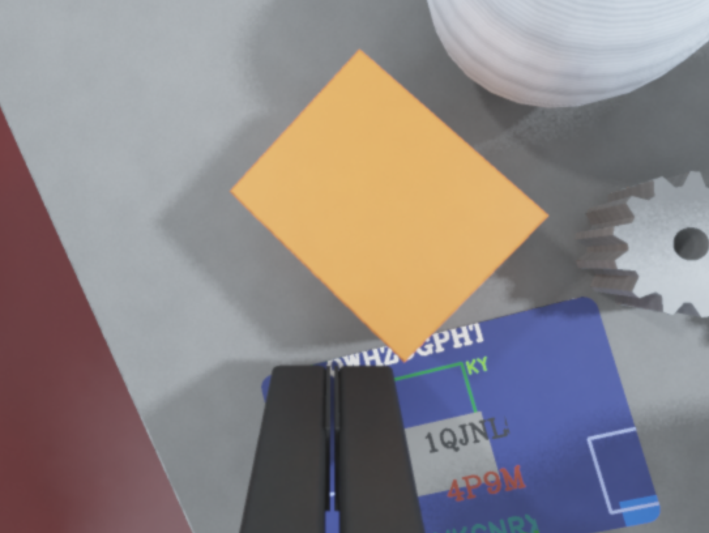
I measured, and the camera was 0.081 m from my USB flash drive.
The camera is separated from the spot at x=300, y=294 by 0.114 m.
